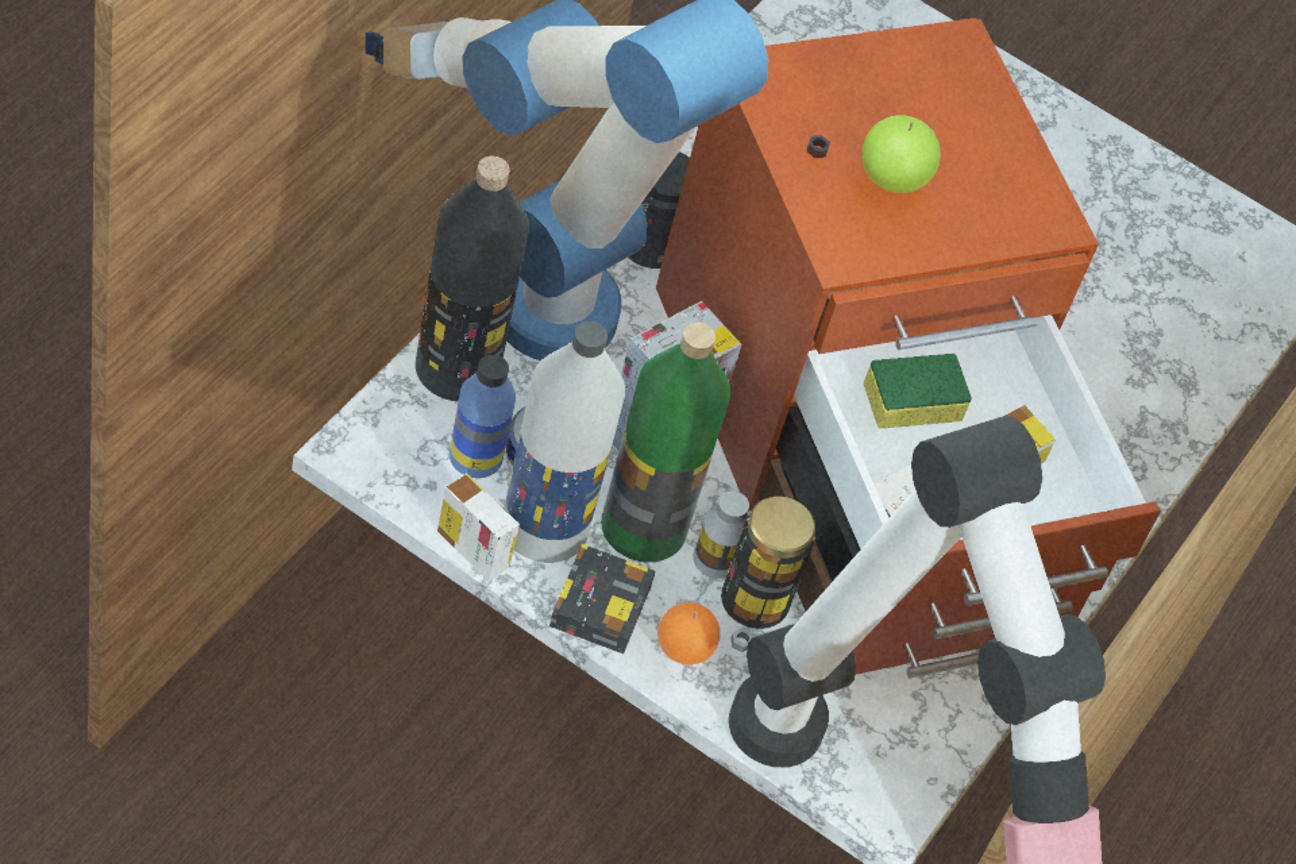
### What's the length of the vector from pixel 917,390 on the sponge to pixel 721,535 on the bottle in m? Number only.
0.24

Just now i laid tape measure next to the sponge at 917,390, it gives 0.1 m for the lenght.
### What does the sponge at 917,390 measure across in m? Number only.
0.07

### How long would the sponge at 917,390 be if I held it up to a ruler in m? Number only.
0.1

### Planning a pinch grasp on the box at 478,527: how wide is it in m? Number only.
0.09

